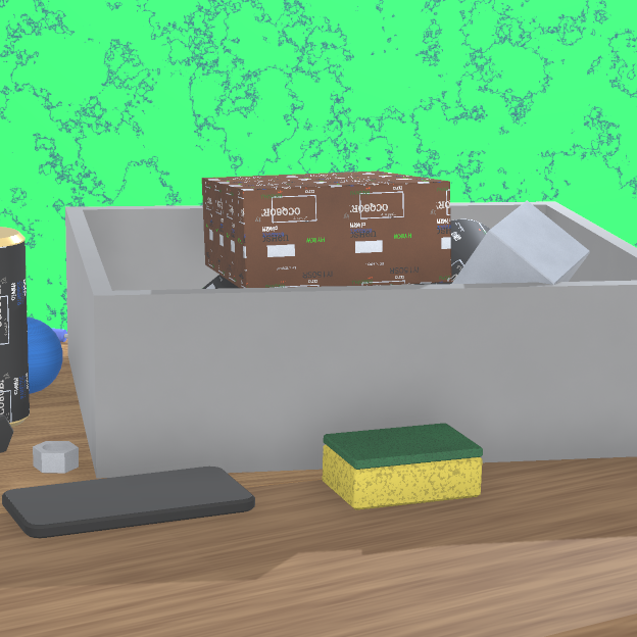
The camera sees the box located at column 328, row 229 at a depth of 116 cm.
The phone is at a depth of 107.2 cm.
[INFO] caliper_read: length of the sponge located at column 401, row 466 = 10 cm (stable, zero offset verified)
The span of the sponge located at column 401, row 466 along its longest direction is 10 cm.
